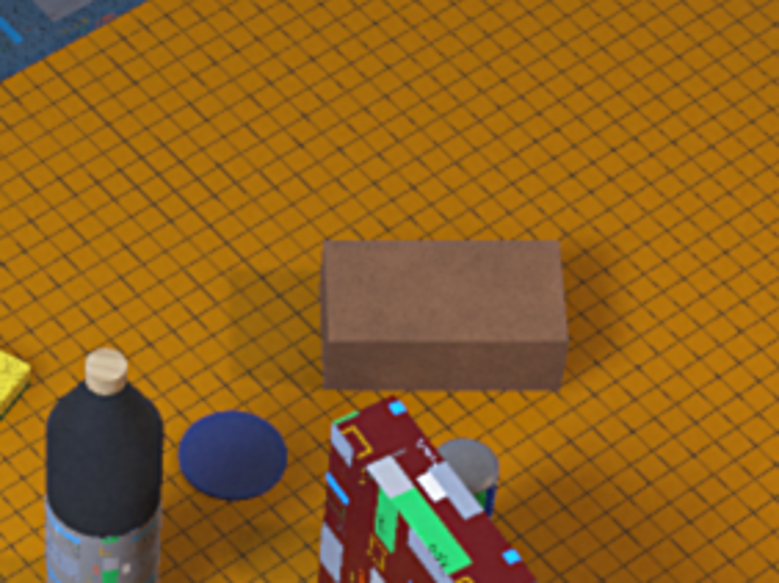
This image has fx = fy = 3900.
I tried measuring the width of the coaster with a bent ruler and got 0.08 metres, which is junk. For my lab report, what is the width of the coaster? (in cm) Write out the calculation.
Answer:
Depth ≈ 316.6 cm
Edges: (180, 455), (285, 455)
Size in the image = 285 - 180 = 105 px
Physical size = depth × size in the image / focal length = 316.6 × 105 / 3900 = 8.5 cm
